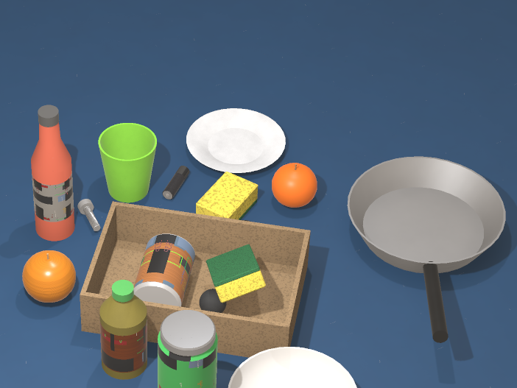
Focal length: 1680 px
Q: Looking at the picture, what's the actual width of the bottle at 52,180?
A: Approximately 0.06 meters
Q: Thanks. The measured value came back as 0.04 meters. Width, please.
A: 0.04 meters
